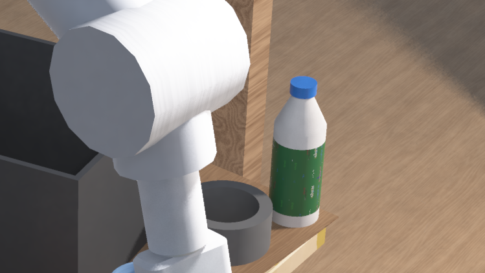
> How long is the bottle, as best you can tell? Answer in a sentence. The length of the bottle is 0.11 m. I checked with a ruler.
The longest visible dimension of the bottle is 0.11 m.
